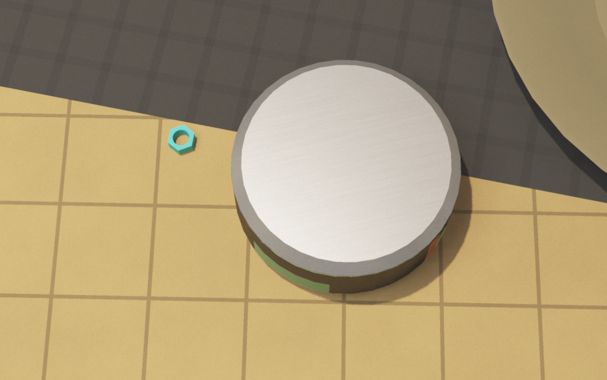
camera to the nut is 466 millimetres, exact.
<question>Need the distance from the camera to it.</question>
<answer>466 millimetres</answer>
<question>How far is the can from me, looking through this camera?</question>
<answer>approx. 425 millimetres</answer>
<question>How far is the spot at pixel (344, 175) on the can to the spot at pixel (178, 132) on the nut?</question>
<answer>approx. 80 millimetres</answer>
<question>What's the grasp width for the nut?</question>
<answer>approx. 11 millimetres</answer>
